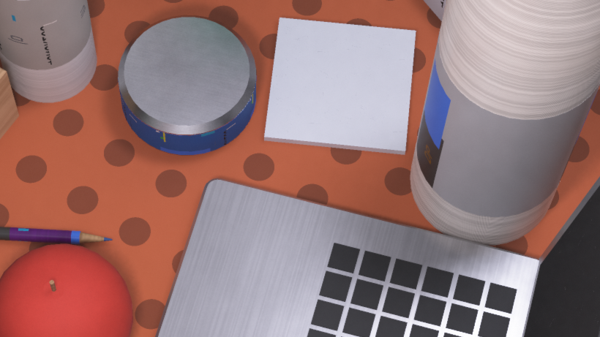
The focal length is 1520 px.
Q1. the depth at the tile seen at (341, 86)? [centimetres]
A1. about 96 cm

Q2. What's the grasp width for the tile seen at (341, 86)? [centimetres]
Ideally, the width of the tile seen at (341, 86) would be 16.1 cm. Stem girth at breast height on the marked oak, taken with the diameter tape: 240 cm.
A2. about 8.7 cm

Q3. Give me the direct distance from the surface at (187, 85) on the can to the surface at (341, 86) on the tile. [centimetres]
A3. about 10.1 cm

